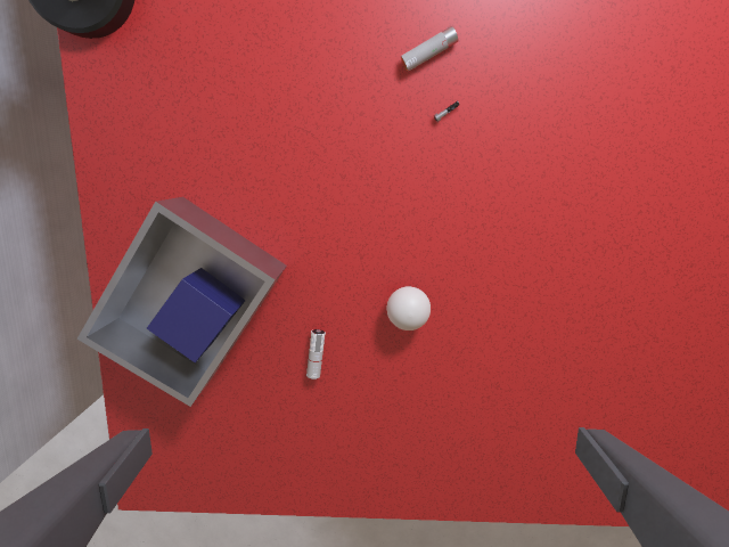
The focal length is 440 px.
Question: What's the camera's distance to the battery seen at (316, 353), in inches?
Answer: ~17.9 inches

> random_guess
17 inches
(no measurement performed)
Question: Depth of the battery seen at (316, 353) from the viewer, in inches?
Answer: ~17.9 inches

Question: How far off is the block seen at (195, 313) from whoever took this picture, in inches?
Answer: ~16 inches

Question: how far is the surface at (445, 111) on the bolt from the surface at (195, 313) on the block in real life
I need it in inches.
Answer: ~11.6 inches

